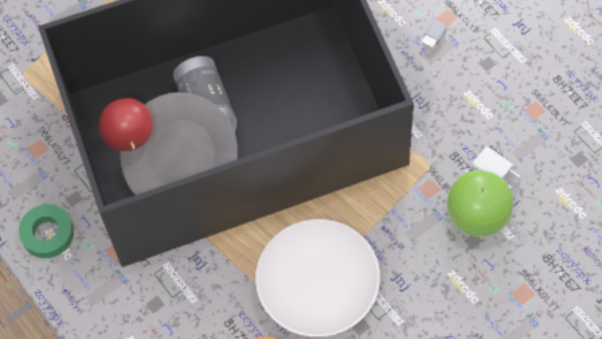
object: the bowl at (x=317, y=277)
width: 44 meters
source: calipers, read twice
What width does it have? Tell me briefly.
It looks closer to 0.15 meters, so I'd double-check that 44 meters.
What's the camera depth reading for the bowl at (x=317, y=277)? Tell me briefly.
Somewhere near 1.74 meters.
